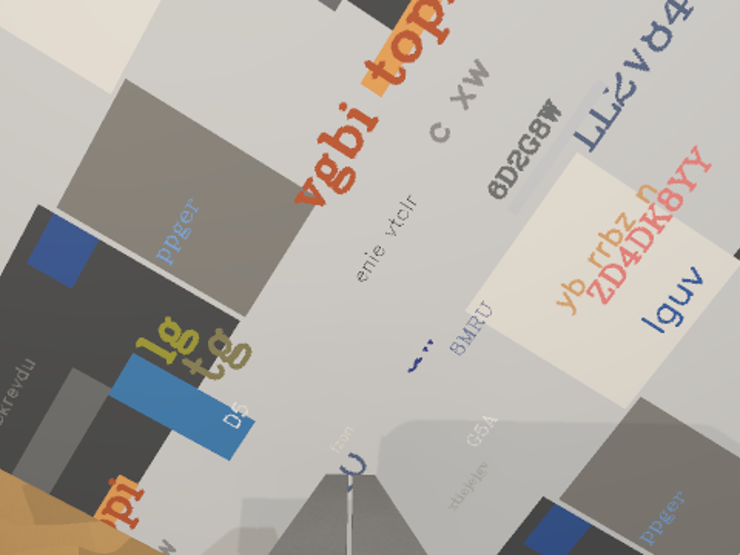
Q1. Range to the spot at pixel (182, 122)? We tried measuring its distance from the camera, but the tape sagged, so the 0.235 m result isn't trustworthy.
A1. 0.155 m

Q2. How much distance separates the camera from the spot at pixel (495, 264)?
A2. 0.164 m

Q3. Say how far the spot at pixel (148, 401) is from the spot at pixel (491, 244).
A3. 0.08 m

